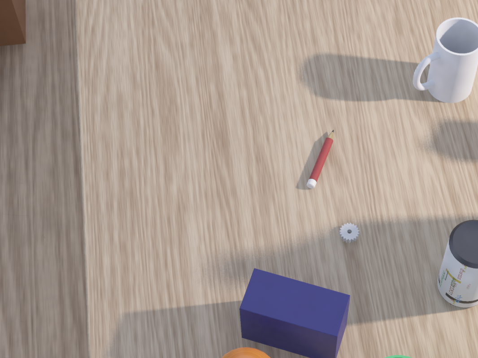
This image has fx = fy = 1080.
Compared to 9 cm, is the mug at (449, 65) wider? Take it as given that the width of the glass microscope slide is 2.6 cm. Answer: no
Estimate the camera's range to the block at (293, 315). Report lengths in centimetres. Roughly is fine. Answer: About 128 cm from the camera.
